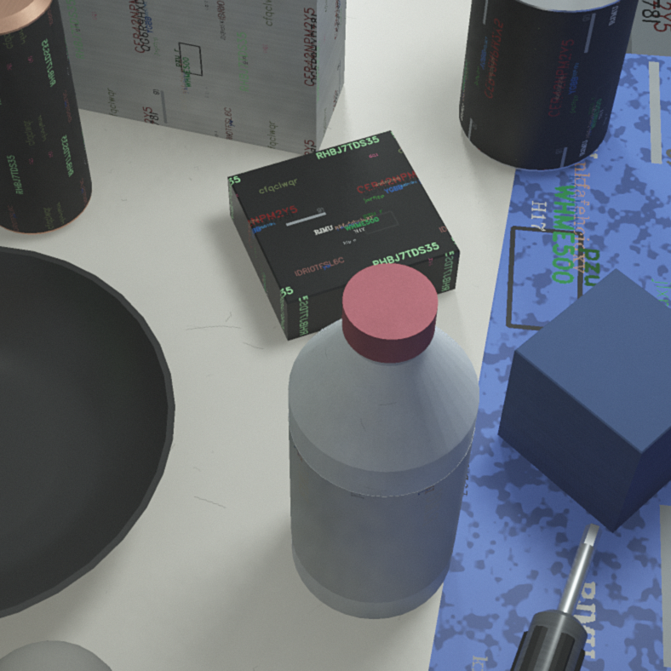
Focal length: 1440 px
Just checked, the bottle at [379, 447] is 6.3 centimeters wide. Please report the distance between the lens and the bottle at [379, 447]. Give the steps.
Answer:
Physical size ≈ 6.3 cm (as stated)
Edges: (289, 441), (472, 441)
Apparent size = 472 - 289 = 183 px
Depth = focal length × physical size / apparent size = 1440 × 6.3 / 183 = 49.6 cm
